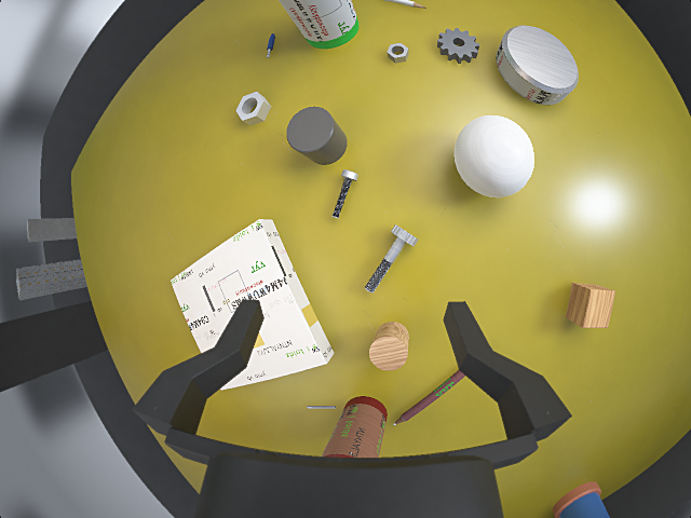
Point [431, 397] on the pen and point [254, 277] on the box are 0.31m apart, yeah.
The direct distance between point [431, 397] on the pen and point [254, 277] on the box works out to 0.31m.
